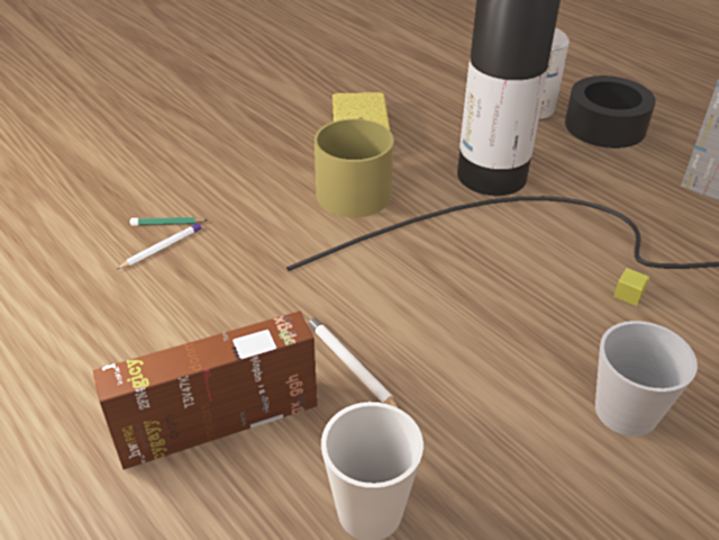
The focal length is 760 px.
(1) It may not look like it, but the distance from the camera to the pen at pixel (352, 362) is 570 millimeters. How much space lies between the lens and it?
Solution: The depth is 570 millimeters.
